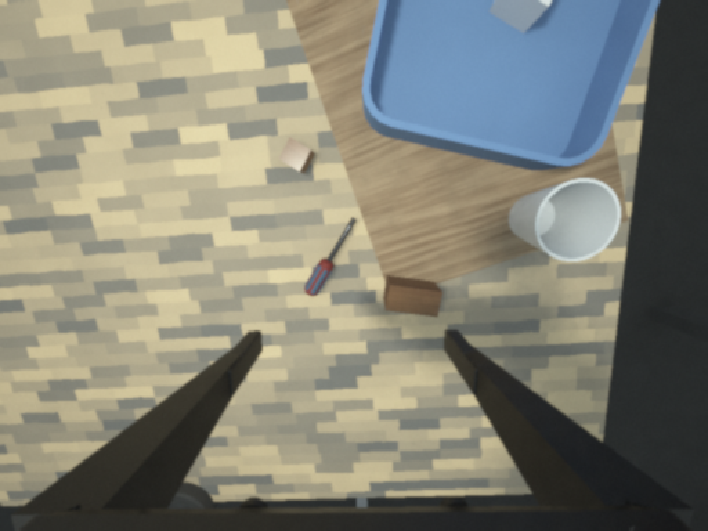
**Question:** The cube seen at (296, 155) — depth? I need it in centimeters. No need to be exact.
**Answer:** 32 cm

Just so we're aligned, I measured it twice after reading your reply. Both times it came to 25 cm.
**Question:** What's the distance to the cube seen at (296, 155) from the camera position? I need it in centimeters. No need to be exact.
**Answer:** 25 cm

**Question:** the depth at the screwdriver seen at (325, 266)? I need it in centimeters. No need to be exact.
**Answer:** 28 cm

